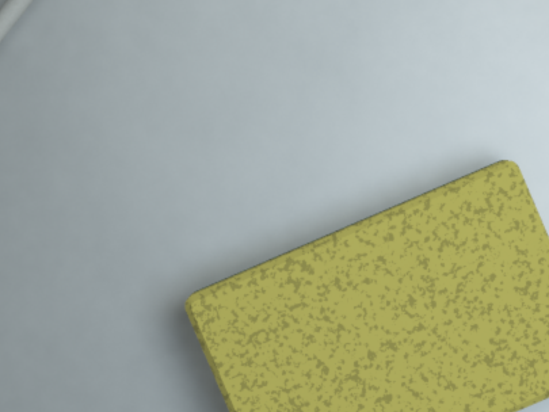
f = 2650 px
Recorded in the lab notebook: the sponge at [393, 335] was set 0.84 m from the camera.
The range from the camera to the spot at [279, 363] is 0.841 m.
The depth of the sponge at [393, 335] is 0.84 m.
